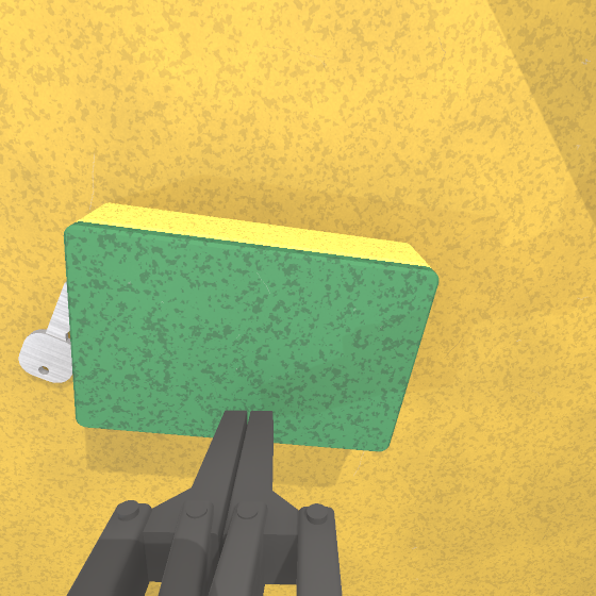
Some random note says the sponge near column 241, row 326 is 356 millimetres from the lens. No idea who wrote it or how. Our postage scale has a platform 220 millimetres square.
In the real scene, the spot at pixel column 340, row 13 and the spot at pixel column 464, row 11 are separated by 38 millimetres, point to point.
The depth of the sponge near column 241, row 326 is 140 millimetres.
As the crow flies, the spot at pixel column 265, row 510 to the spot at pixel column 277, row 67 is 126 millimetres.
